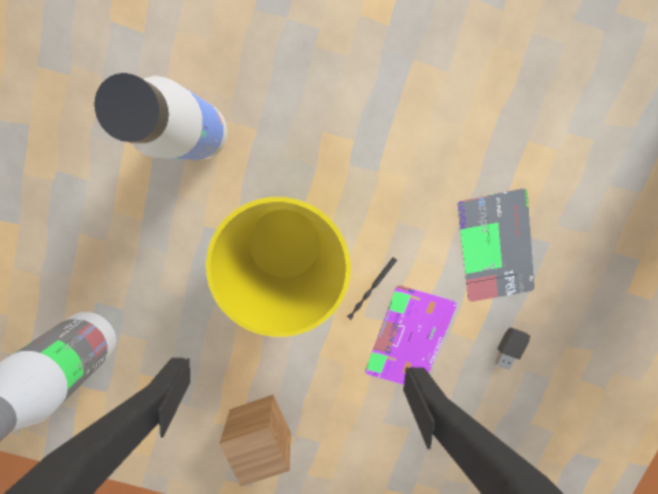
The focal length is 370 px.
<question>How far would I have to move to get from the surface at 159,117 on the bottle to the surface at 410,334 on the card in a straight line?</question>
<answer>approx. 258 mm</answer>
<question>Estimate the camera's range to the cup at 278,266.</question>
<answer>approx. 306 mm</answer>
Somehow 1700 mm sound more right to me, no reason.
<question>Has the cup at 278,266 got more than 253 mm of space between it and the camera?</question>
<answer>yes</answer>
